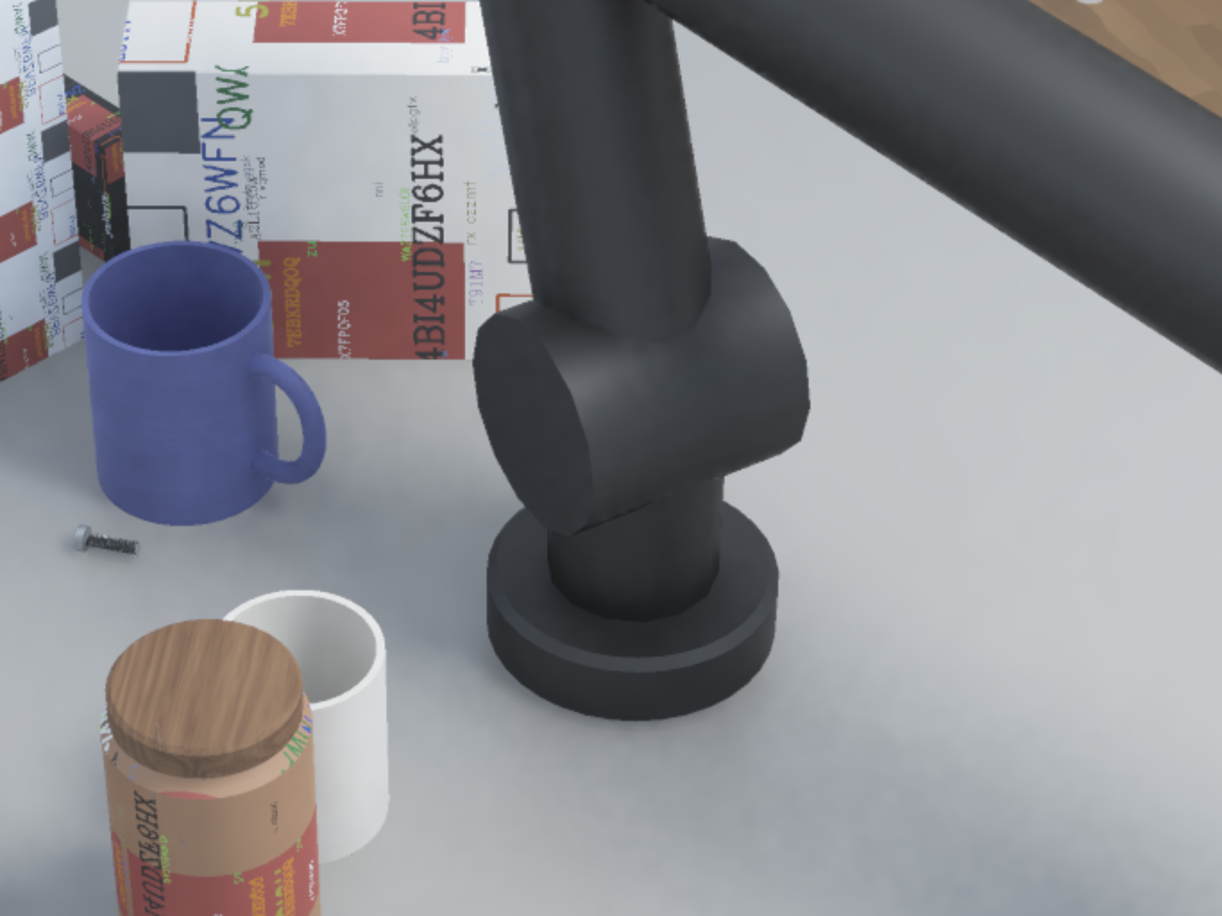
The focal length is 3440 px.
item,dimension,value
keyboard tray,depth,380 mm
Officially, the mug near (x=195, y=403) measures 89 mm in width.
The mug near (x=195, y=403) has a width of 89 mm.
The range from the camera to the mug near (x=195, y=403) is 1430 mm.
